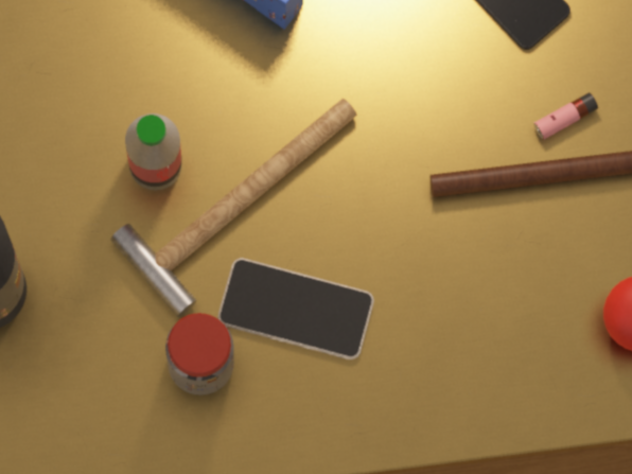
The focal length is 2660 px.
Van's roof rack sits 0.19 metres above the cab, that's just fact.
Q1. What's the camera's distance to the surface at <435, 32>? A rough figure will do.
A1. 2.9 metres

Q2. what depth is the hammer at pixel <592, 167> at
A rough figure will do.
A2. 2.9 metres

